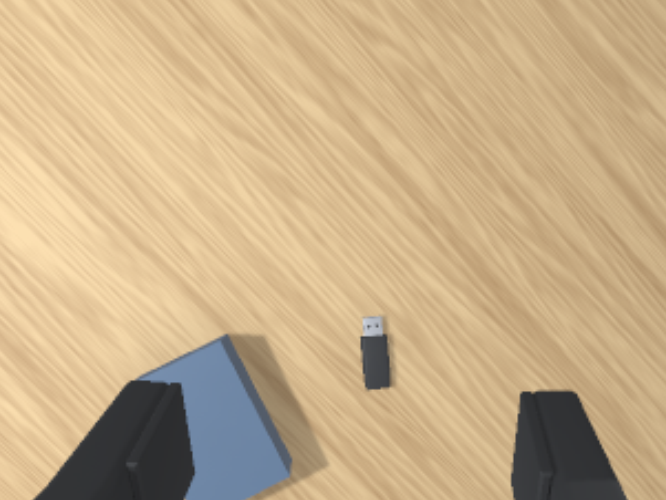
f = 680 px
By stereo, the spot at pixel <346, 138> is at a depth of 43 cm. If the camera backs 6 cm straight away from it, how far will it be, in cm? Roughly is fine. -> 49 cm
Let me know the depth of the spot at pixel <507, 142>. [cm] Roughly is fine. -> 43 cm
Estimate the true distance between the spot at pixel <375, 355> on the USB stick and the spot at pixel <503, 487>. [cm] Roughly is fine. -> 13 cm
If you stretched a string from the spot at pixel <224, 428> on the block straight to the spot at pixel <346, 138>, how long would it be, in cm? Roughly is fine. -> 19 cm
